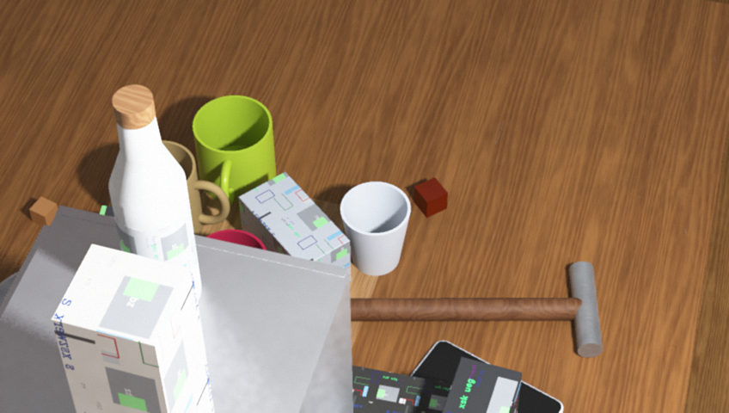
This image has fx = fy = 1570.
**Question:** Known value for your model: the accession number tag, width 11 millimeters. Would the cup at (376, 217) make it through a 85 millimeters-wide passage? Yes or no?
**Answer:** Yes

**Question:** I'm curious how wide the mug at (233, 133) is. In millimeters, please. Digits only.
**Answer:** 88

